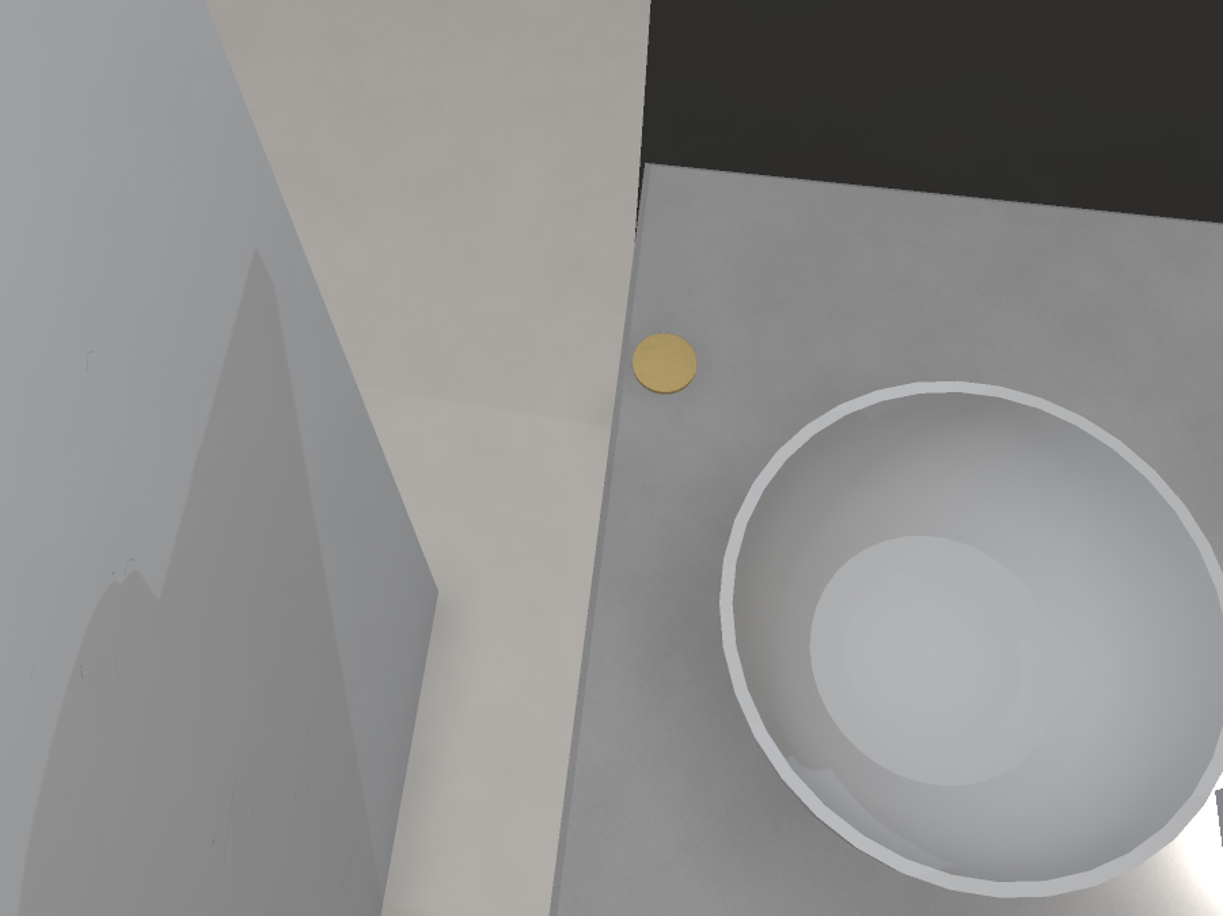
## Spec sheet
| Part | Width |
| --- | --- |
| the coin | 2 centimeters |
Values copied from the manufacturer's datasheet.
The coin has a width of 2 centimeters.
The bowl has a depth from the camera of 38 centimeters.
